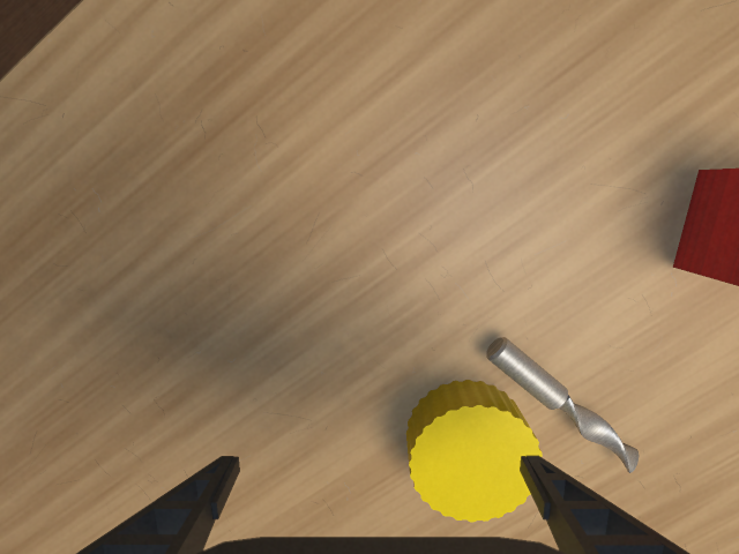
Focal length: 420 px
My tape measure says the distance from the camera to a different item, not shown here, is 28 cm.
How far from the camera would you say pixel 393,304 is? about 19 cm
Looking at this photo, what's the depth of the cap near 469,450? about 17 cm
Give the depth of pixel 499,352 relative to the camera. about 18 cm
